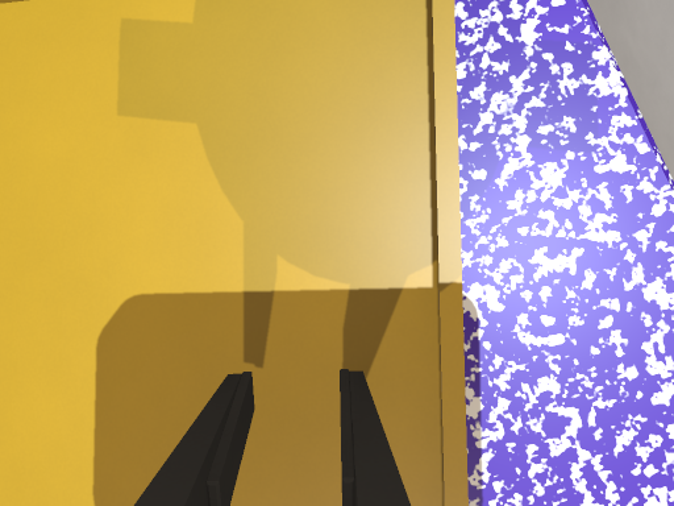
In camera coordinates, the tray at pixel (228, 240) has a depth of 5.4 inches.
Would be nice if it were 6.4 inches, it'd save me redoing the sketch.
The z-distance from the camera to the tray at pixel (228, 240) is 5.4 inches.
